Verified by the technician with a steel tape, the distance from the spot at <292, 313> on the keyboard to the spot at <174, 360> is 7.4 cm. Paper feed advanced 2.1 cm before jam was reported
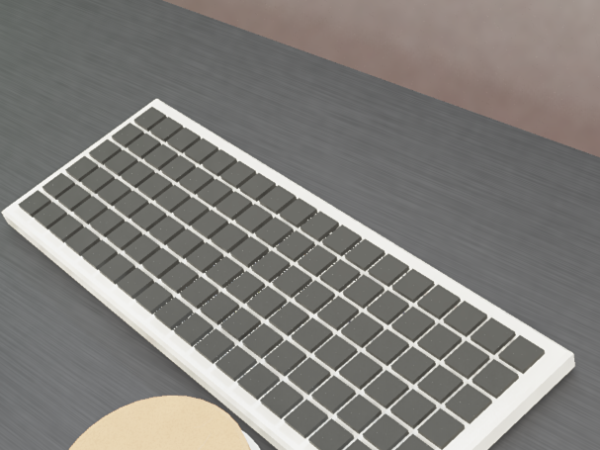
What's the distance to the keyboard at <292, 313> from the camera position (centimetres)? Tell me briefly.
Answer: The camera is 67.3 cm from the keyboard at <292, 313>.
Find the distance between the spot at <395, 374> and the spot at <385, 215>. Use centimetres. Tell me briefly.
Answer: I get 13.6 cm.
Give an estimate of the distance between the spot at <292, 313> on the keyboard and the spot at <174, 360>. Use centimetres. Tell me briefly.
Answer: I get 7.4 cm.
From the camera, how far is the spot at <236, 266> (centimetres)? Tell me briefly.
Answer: That's 71 cm.
